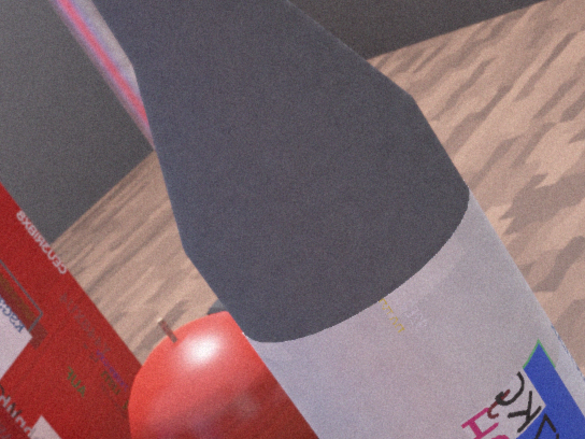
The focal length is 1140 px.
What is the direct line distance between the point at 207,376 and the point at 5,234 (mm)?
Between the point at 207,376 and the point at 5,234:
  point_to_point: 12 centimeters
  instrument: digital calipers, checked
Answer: 120 mm
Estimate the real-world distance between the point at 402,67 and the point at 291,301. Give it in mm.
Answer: about 643 mm
